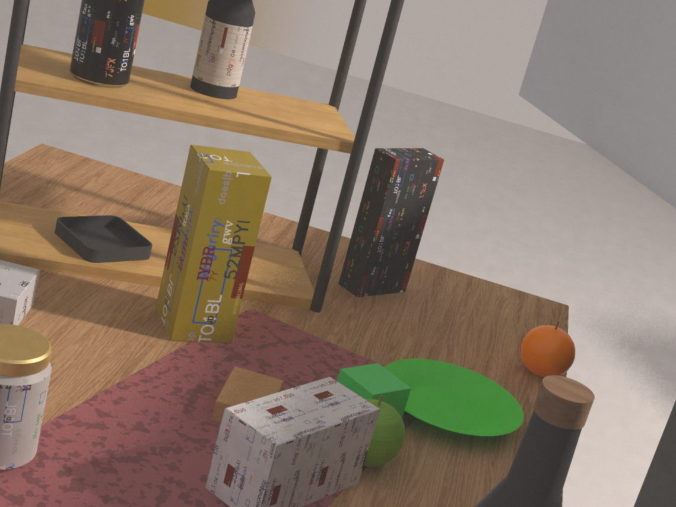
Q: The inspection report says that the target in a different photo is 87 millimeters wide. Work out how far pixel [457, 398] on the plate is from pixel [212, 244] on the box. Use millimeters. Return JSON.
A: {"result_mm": 315}
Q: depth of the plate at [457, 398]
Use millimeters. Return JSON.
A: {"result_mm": 1297}
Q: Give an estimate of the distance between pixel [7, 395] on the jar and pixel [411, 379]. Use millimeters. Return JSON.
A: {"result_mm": 497}
